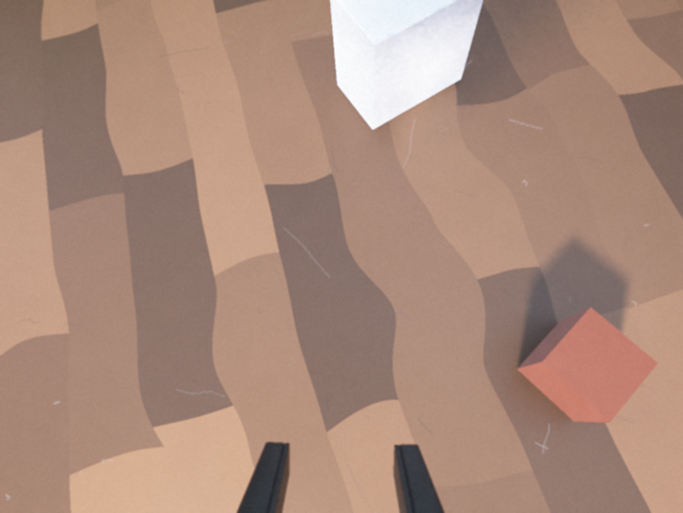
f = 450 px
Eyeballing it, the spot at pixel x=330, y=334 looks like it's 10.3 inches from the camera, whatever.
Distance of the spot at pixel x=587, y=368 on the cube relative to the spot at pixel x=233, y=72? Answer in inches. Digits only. 12.2
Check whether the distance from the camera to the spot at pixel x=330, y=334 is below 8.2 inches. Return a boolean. false
